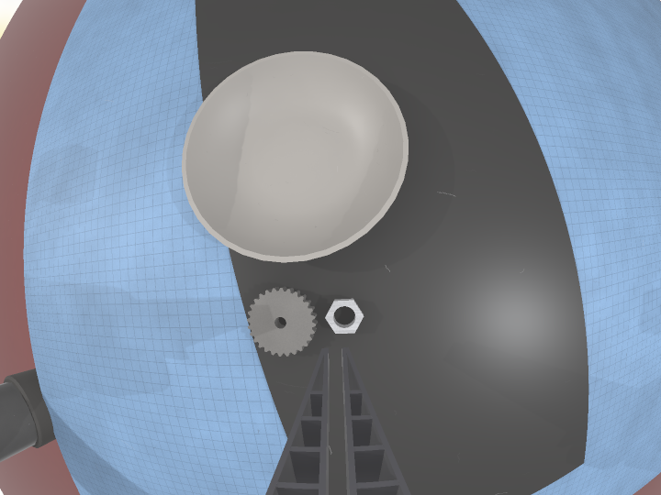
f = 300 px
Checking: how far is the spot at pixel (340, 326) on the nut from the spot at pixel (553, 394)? Estimated: 17.5 centimeters.
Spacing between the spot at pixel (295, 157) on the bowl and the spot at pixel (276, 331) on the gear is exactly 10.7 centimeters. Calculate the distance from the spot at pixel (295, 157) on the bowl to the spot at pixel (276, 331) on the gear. 10.7 centimeters, going by the figure you gave.
